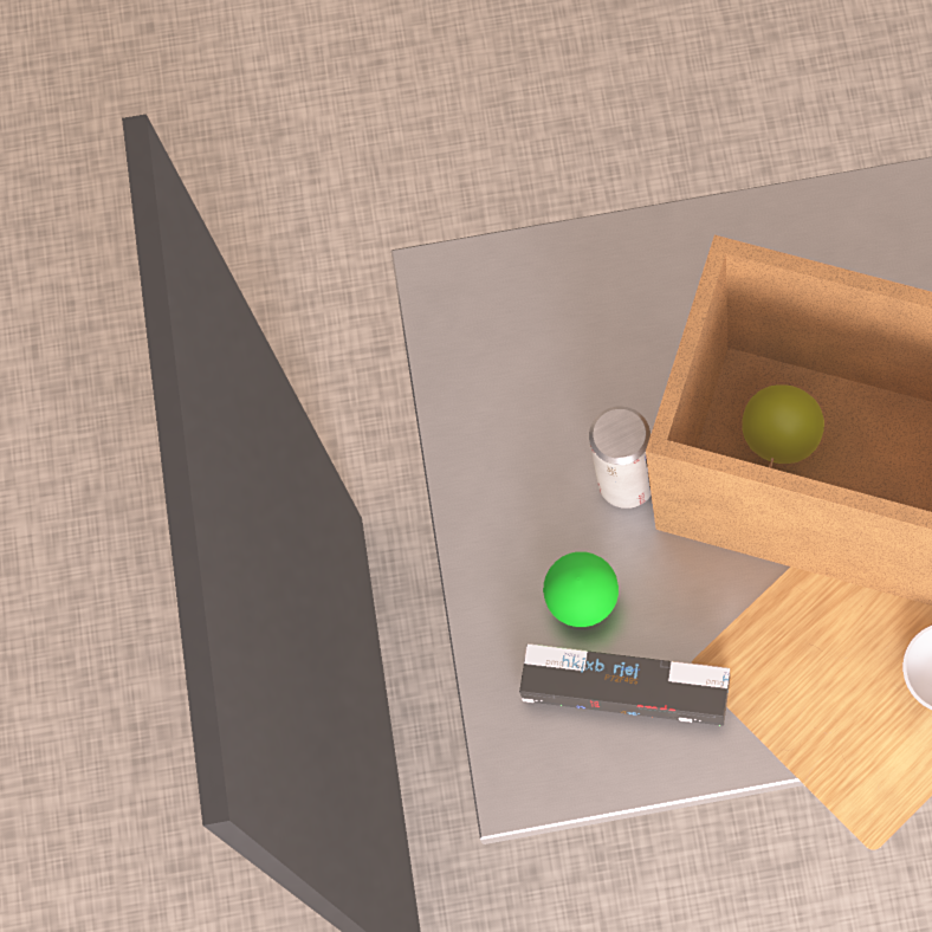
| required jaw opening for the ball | 0.06 metres |
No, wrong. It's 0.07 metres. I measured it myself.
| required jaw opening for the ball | 0.07 metres |
